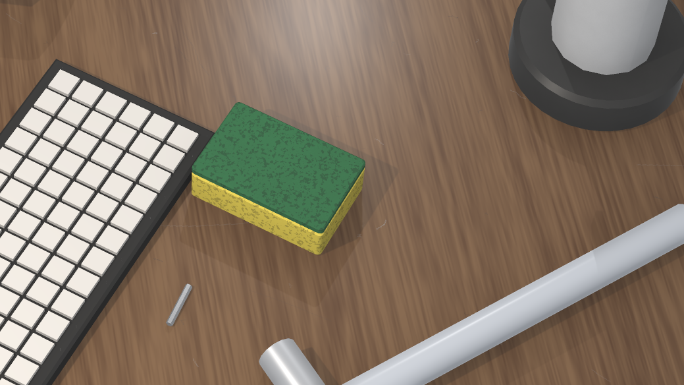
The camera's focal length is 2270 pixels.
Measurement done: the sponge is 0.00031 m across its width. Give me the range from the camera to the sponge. 1.52 m
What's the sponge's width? I think there's been a mix-up: it looks like 0.07 m, not 0.00031 m.
